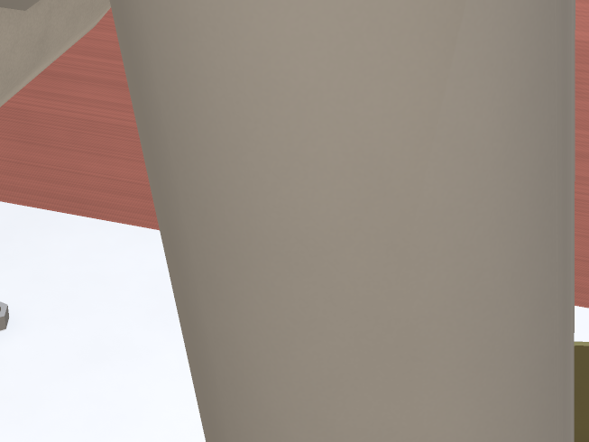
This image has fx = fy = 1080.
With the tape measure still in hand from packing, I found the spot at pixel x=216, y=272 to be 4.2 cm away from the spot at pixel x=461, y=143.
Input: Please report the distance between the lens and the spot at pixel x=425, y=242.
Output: 14.9 cm from the camera.
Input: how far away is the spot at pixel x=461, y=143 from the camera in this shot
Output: 14.4 cm from the camera.
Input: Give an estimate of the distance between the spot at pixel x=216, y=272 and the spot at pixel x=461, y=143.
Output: Using the given value, 4.2 cm.
